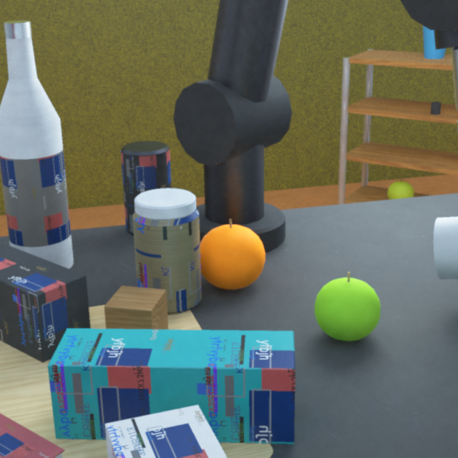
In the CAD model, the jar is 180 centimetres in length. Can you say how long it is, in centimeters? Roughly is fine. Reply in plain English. That 180 centimetres doesn't fit this picture. I'd estimate 14 centimetres.
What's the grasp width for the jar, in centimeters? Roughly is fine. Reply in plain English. I'd say 7 centimetres.
